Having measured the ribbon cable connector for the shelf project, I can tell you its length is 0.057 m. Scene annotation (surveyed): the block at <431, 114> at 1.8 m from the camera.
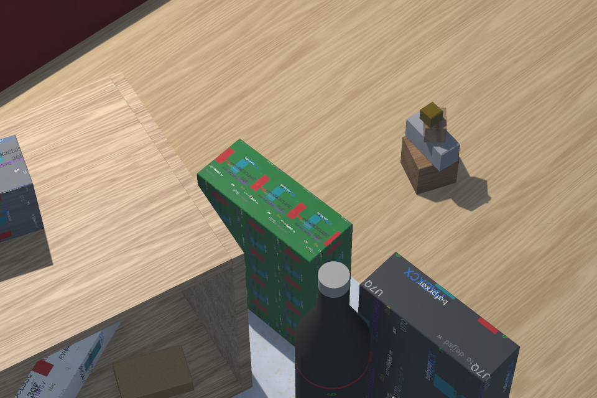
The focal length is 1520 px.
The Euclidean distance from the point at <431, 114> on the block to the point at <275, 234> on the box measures 0.29 m.
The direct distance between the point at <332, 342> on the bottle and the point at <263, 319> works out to 0.28 m.
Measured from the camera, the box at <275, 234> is 1.62 m away.
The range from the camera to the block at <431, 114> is 1.8 m.
